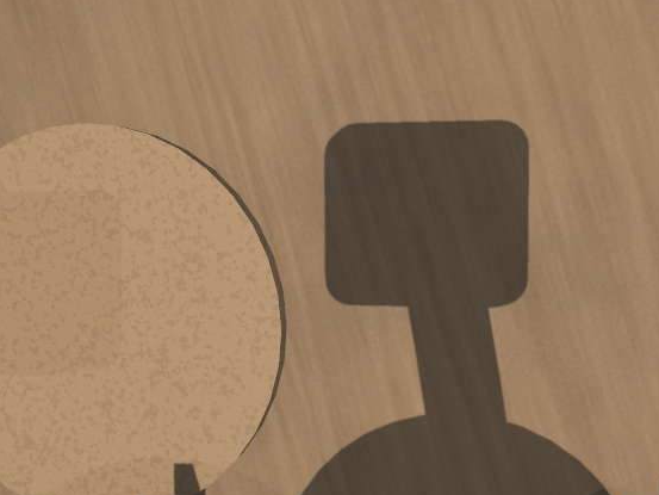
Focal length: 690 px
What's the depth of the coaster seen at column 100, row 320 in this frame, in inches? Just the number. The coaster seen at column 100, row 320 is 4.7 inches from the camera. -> 4.7
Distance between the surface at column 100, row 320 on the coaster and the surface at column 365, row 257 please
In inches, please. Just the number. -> 1.8
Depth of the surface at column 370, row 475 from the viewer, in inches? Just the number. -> 4.5
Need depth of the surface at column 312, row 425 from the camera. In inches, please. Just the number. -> 4.5
